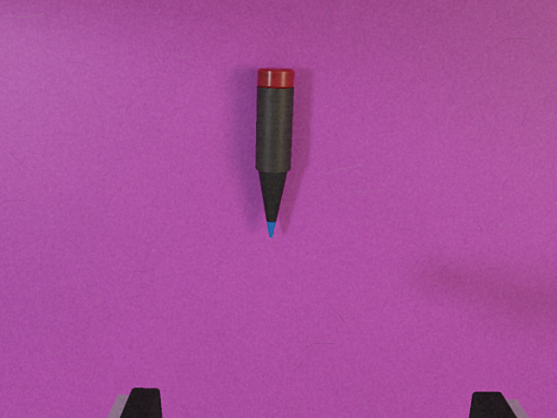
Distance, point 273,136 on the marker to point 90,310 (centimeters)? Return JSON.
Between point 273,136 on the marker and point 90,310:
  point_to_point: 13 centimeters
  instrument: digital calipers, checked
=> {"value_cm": 13}
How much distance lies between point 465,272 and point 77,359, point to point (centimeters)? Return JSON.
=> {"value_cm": 20.1}
